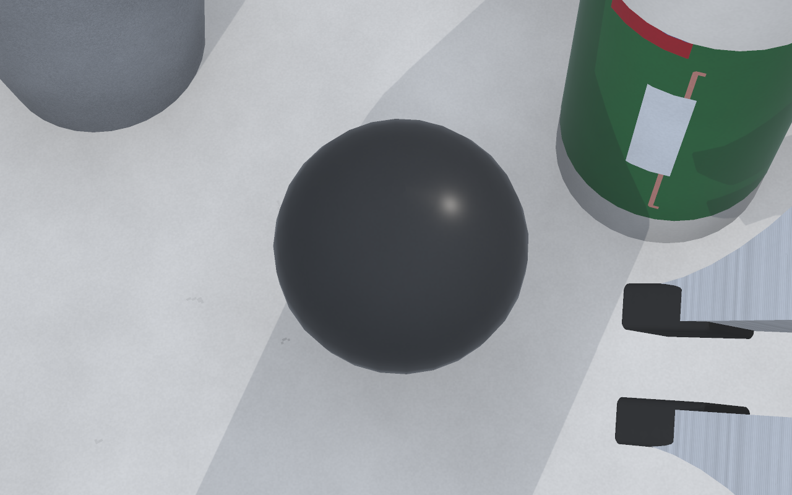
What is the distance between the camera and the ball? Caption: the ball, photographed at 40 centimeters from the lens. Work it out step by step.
Distance = 40.0 cm, as given
There's nothing to calculate: the depth is 40.0 cm.
